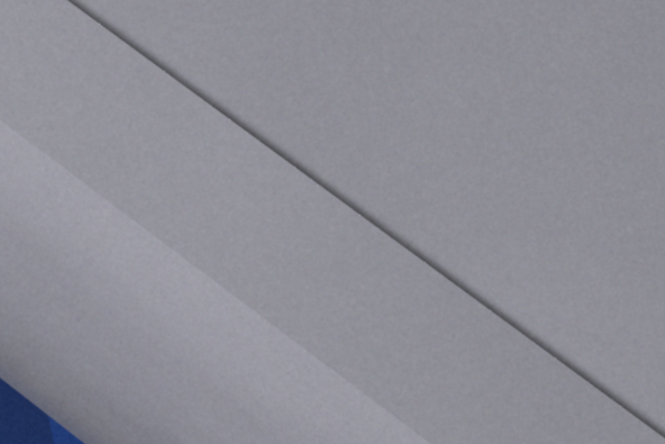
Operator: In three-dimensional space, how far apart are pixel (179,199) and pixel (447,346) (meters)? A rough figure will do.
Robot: Somewhere around 0.03m.
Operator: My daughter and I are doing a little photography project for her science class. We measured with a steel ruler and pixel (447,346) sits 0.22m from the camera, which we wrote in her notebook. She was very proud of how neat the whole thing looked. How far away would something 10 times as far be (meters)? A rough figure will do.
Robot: Going by the figure you gave, it's 2.2m.
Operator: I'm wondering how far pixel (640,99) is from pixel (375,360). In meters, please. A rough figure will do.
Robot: 0.04m
